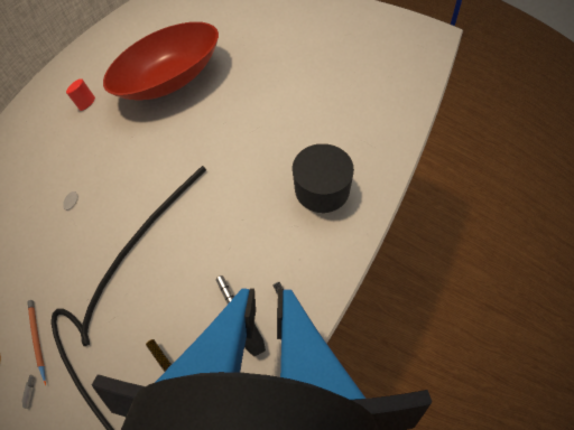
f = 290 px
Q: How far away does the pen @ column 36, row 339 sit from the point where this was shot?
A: roughly 173mm
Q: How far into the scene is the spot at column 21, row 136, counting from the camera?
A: roughly 320mm
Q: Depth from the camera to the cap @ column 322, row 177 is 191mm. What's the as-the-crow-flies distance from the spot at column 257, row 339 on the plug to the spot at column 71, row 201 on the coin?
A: roughly 240mm
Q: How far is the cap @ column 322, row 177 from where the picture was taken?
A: 191mm
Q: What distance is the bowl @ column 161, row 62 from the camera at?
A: roughly 324mm
